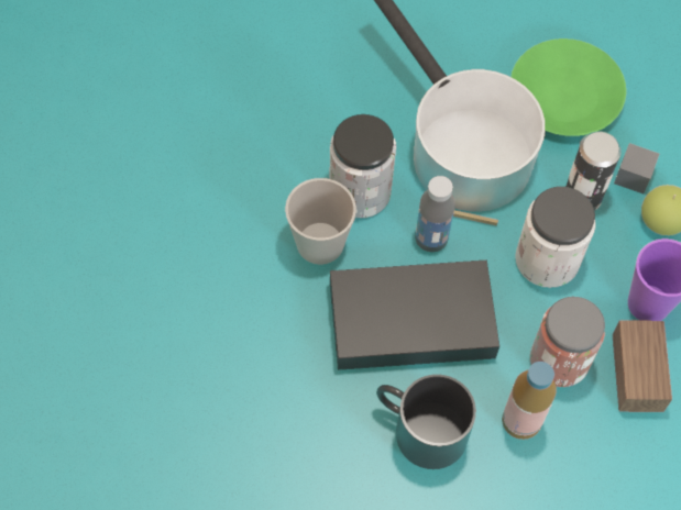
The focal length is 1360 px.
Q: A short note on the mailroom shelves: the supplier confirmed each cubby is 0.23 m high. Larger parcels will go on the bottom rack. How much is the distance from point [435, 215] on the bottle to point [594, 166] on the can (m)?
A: Roughly 0.21 m in a straight line.
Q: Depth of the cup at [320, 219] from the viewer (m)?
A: Roughly 1.84 m.
